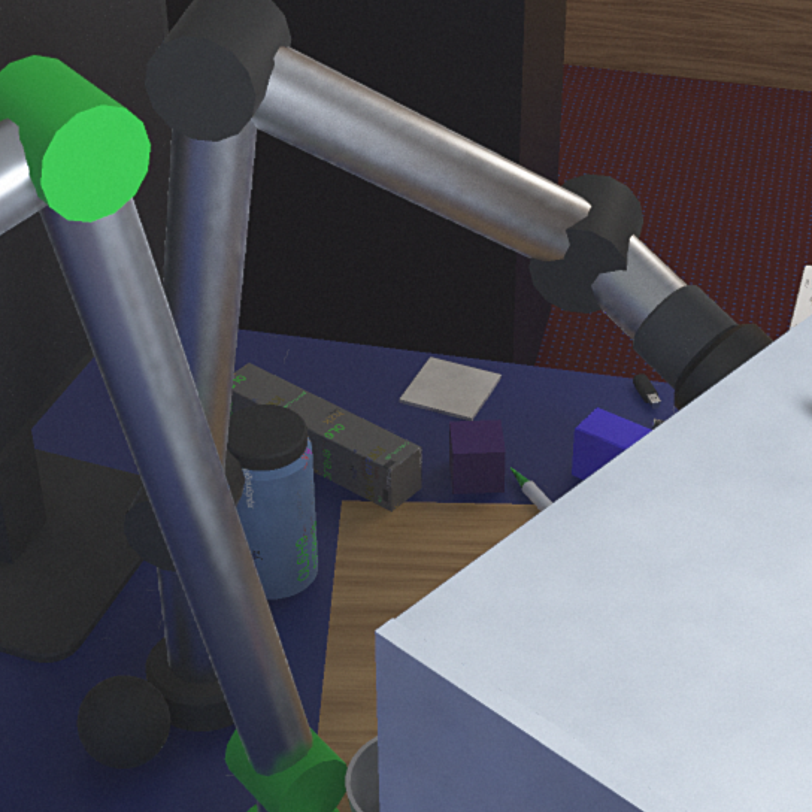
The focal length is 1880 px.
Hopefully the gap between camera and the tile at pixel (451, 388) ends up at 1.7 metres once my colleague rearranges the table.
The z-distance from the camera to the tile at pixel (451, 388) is 1.67 metres.
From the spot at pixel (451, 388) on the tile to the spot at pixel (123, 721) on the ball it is 0.51 metres.
